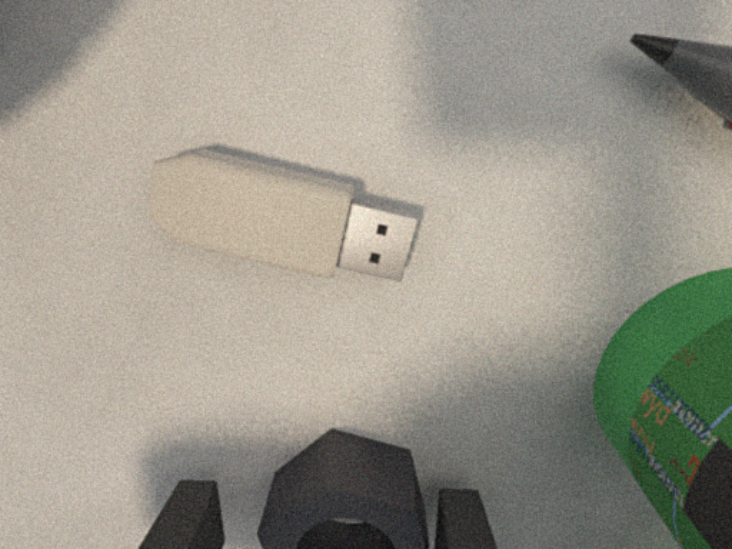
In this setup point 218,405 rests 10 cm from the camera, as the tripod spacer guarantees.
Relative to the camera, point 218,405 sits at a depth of 10 cm.
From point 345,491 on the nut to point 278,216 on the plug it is 5 cm.
